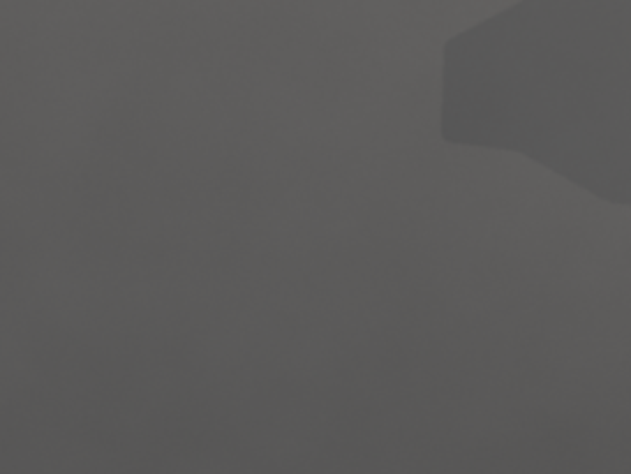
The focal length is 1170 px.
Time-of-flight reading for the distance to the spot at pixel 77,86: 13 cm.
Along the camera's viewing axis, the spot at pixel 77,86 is 13 cm out.
